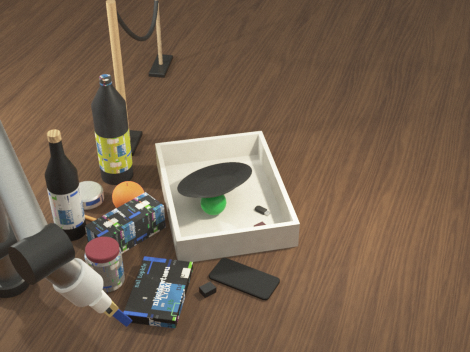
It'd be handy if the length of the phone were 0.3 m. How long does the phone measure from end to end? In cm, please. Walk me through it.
Depth ≈ 180.8 cm
Endpoints: (214, 267), (274, 290)
Size in pixels = √((274 - 214)² + (290 - 267)²) = 64 px
Focal length ≈ 770 px
Real size = depth × size in pixels / focal length = 180.8 × 64 / 770 = 15.0 cm
